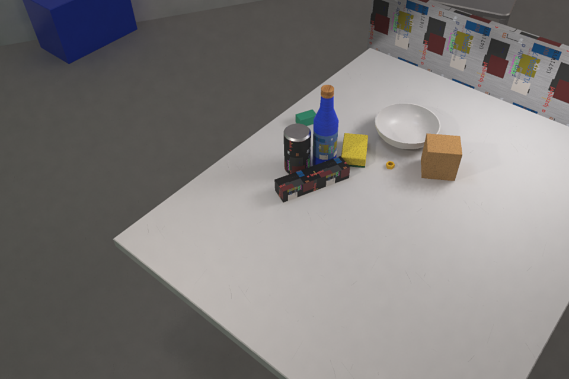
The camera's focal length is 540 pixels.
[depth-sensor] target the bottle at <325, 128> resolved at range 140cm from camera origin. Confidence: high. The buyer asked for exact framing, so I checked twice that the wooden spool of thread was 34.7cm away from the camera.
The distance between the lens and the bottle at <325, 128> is 140cm.
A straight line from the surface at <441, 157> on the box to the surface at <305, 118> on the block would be 42.8cm long.
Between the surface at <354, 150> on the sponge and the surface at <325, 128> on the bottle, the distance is 15.7cm.
